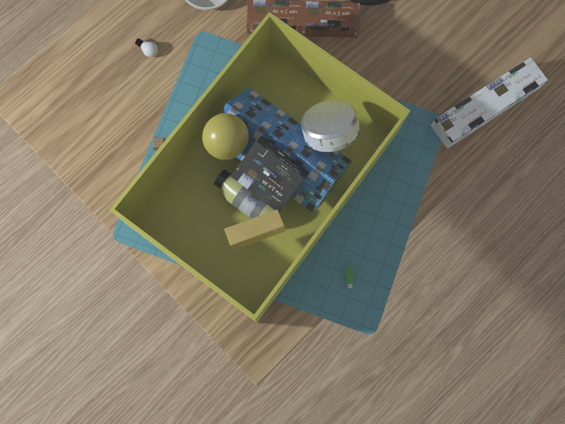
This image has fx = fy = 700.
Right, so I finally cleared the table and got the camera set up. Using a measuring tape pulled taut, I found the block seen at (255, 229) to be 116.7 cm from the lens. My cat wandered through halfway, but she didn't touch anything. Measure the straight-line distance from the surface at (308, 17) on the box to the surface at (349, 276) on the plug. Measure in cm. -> 49.1 cm.
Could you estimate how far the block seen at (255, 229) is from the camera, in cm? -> 116.7 cm.
